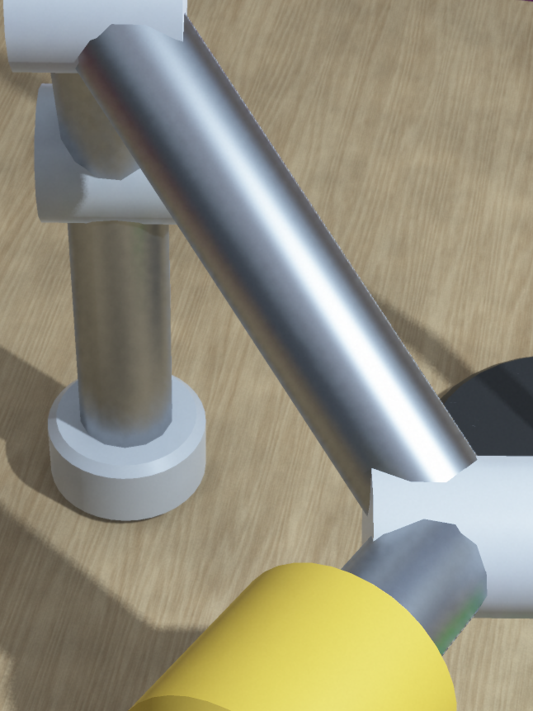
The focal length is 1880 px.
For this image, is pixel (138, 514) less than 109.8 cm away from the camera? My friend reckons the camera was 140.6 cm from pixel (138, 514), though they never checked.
Yep.

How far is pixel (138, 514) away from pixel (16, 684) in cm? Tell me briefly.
In the real scene, pixel (138, 514) and pixel (16, 684) are separated by 9.7 cm, point to point.

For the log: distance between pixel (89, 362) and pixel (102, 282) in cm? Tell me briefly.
Measured point to point, pixel (89, 362) and pixel (102, 282) are 4.9 cm apart.

